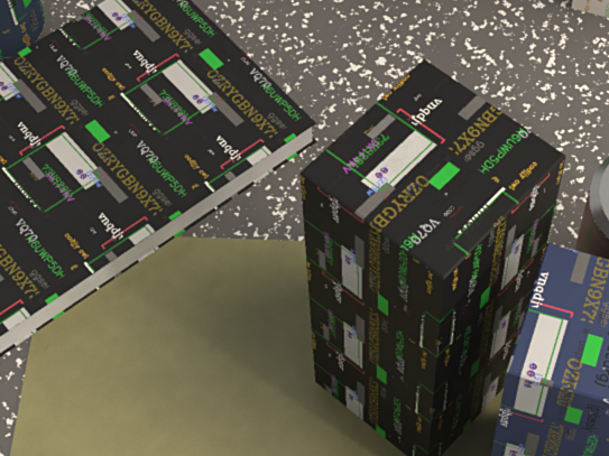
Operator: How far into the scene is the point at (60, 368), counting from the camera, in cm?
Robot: 73.6 cm
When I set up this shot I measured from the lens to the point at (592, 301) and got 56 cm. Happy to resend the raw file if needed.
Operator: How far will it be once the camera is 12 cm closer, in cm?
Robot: 44 cm
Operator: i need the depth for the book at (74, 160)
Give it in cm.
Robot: 78.8 cm
